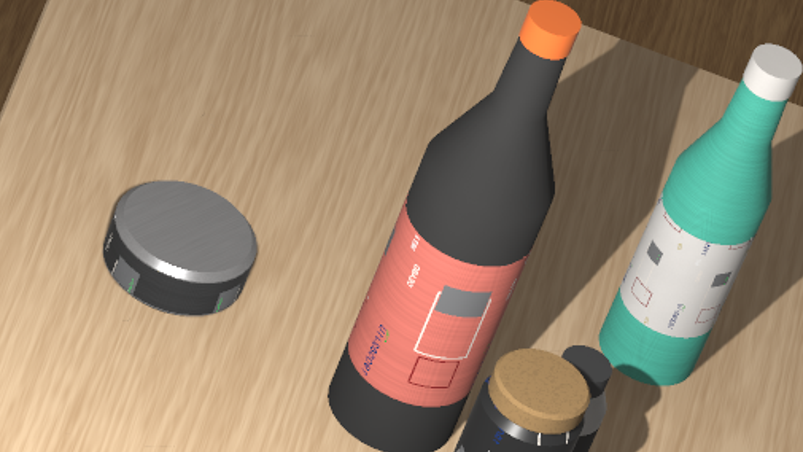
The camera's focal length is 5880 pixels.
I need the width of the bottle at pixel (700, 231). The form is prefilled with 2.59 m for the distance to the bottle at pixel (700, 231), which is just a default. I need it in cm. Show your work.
Distance: about 340.2 cm
Edge pixels: (661, 191), (754, 234)
Apparent span = sqrt((754 - 661)^2 + (234 - 191)^2) = 102 px
Actual span = distance * apparent span / focal length = 340.2 * 102 / 5880 = 5.9 cm
